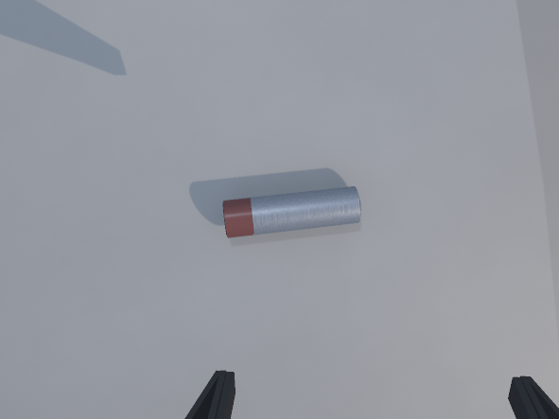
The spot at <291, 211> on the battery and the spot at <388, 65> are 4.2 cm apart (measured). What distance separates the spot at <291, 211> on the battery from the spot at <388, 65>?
4.2 cm

